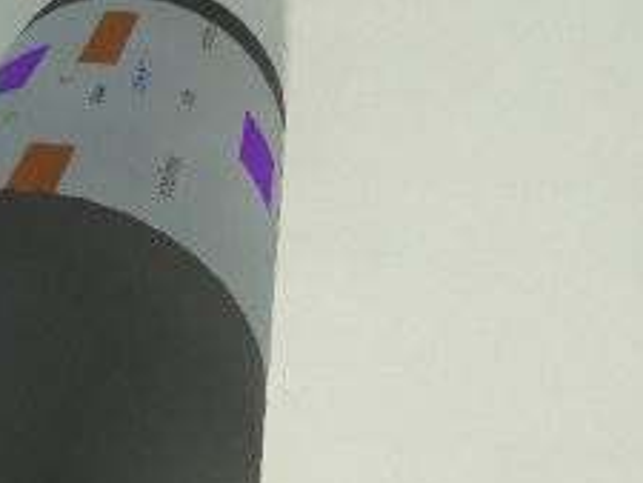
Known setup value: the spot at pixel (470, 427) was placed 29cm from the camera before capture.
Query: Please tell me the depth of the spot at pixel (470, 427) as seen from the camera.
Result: 29cm
